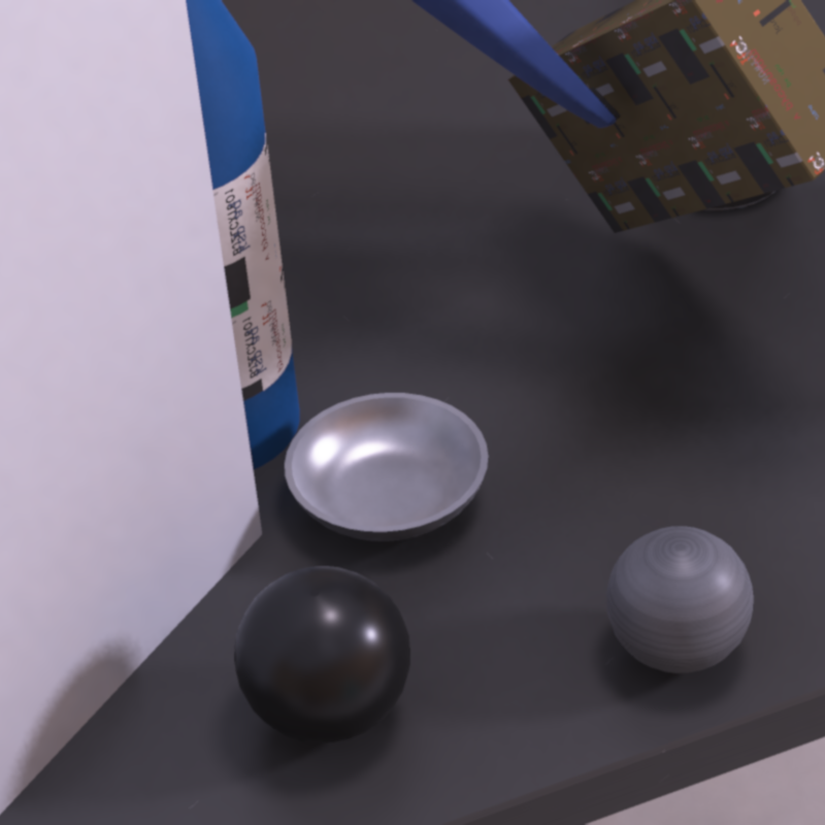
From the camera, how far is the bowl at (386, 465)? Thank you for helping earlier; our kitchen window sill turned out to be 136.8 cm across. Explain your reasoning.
Real size ≈ 8.5 cm
Opposite edges: (285, 467), (486, 467)
Apparent size = 486 - 285 = 201 px
Focal length ≈ 2320 px
Depth = focal length × real size / apparent size = 2320 × 8.5 / 201 = 98.1 cm
